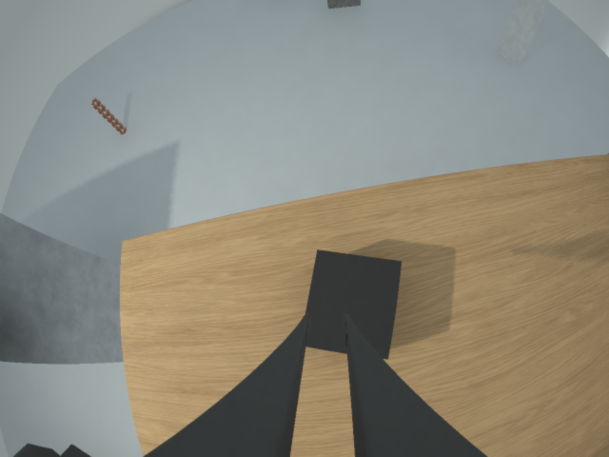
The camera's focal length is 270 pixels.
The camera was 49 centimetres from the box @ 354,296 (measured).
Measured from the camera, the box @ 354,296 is 49 centimetres away.
